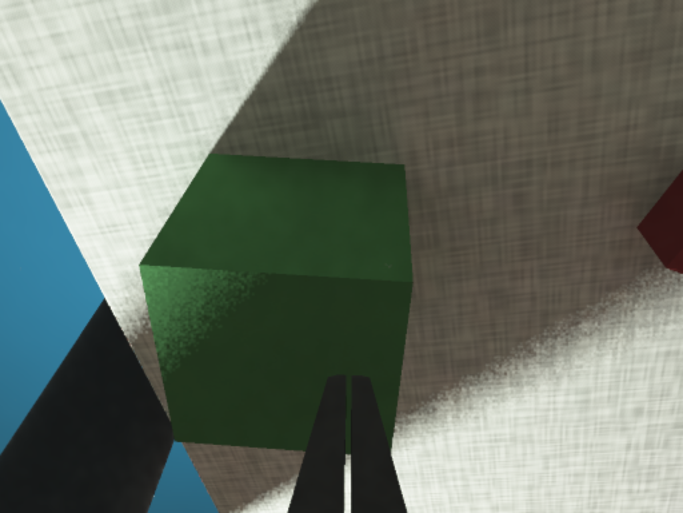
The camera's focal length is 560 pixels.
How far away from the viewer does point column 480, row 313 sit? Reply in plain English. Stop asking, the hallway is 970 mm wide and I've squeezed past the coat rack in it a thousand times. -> Approximately 190 mm.
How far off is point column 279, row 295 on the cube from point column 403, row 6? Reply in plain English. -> Around 77 mm.
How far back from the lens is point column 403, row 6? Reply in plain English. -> Somewhere near 138 mm.
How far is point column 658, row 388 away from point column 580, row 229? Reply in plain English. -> 78 mm or so.
